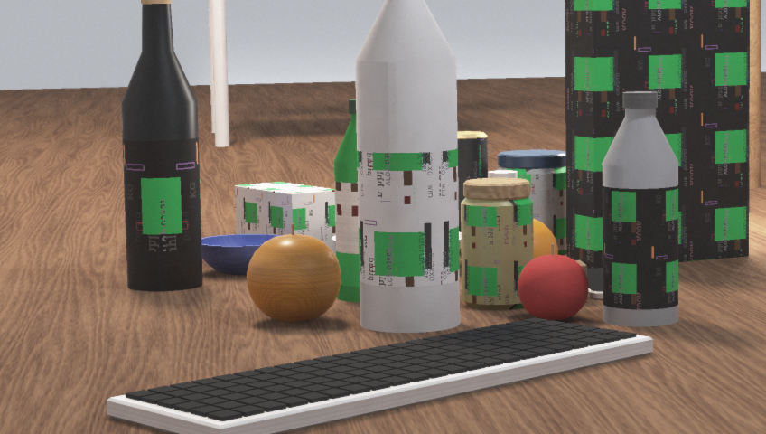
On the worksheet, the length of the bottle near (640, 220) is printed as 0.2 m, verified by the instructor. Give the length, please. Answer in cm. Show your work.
Actual size = 20.0 cm, as given
So the length is 20.0 cm.
